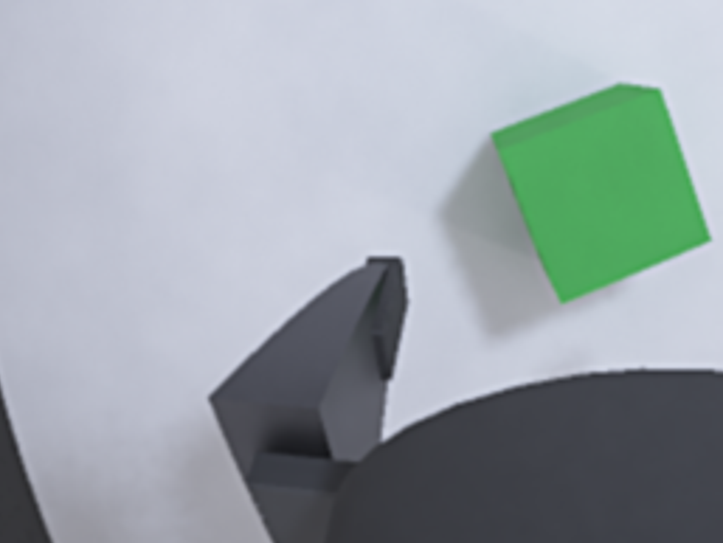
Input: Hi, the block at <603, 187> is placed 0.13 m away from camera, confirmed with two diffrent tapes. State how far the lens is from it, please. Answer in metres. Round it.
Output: 0.13
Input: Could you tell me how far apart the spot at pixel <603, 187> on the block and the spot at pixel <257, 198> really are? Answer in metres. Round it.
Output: 0.08
